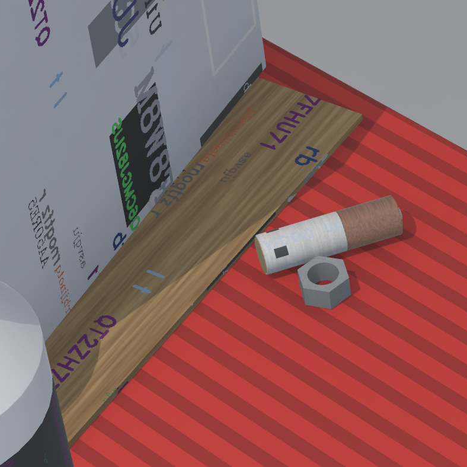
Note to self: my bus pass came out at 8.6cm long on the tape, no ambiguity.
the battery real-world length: 5.2cm
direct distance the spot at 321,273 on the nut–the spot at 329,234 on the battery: 1.4cm
